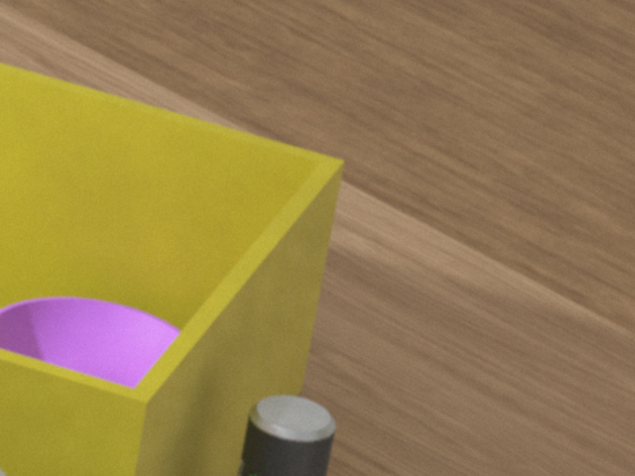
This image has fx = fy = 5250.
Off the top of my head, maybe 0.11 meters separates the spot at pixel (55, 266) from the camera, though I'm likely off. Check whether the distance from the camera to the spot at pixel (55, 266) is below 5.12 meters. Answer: Yes.
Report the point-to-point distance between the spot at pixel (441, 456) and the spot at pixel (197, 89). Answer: 2.61 meters.
